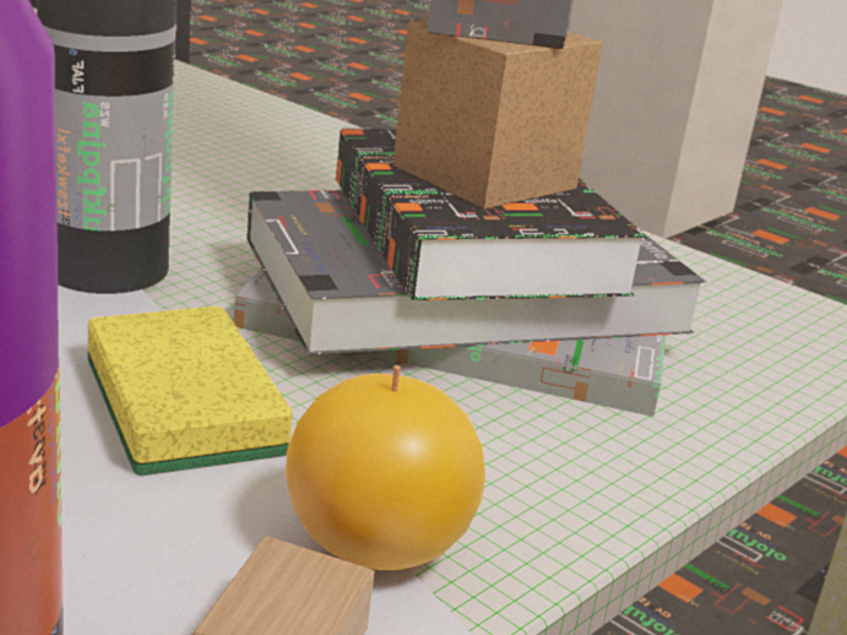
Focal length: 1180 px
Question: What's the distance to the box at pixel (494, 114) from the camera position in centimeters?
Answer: 59.4 centimeters

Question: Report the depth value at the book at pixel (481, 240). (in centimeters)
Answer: 58.2 centimeters

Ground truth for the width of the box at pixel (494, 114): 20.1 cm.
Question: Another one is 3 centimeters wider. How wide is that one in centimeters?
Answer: 23.1 centimeters

